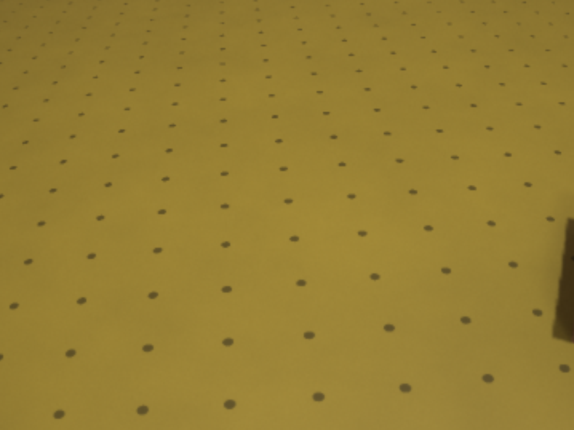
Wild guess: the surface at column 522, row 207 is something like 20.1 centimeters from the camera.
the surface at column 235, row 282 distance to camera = 23.2 centimeters
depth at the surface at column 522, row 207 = 26.3 centimeters
